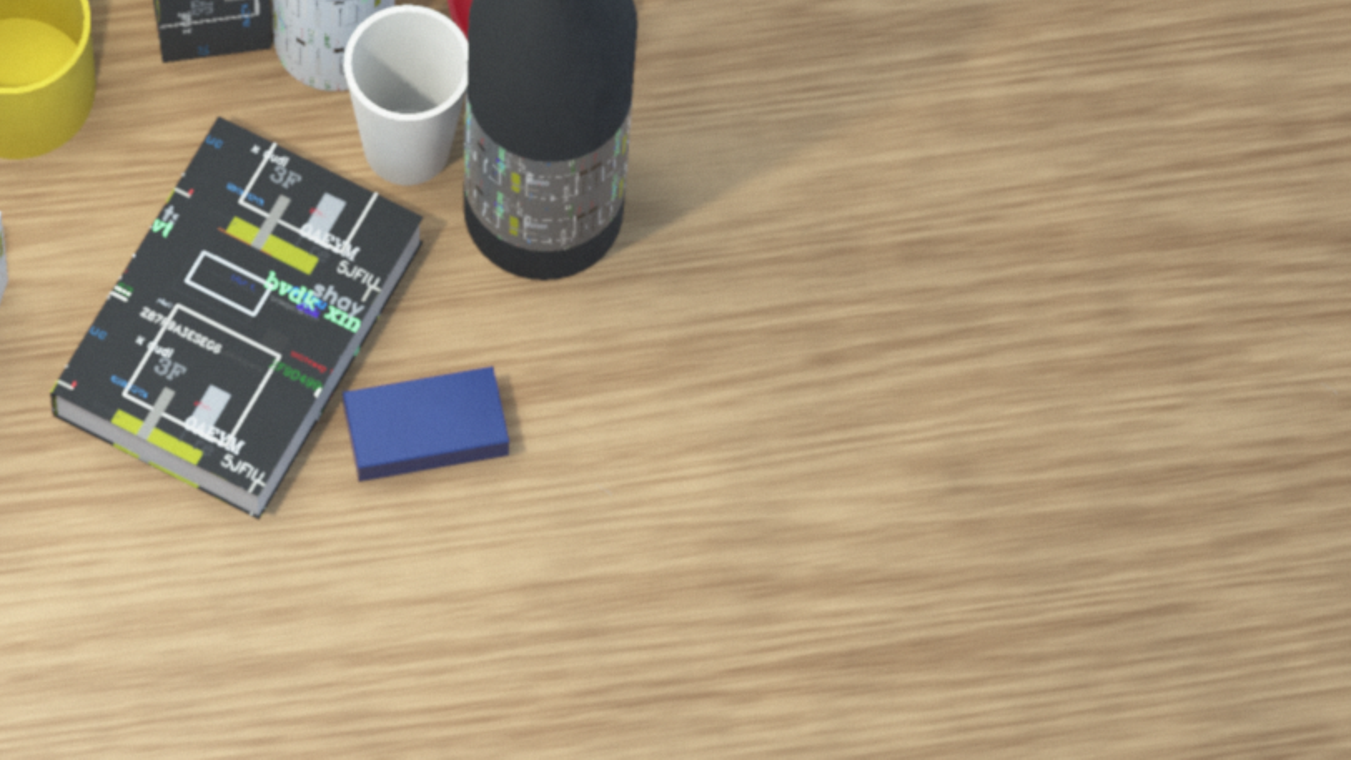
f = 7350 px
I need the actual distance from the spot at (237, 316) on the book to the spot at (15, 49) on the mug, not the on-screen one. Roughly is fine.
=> Straight line: 0.2 m.
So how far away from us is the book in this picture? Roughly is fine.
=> 3.9 m from the camera.
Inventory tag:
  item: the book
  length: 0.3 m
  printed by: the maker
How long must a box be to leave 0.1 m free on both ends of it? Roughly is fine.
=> Going by the figure you gave, it's 0.5 m.
